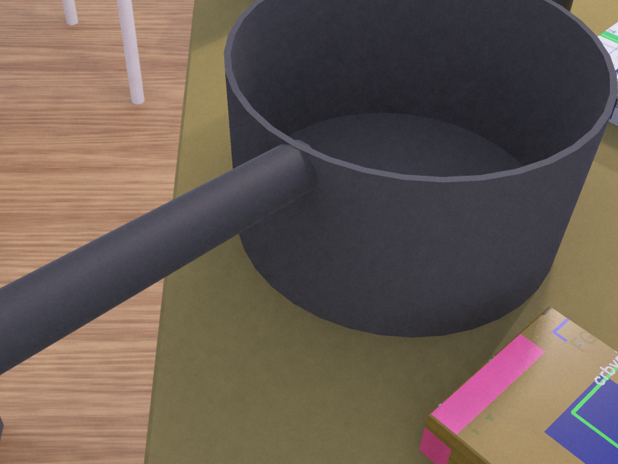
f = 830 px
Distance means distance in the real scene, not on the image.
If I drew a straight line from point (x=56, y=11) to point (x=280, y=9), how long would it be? 1827 millimeters
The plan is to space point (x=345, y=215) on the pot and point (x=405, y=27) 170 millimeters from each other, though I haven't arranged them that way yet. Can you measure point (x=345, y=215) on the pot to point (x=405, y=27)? 163 millimeters
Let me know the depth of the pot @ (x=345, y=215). 329 millimeters
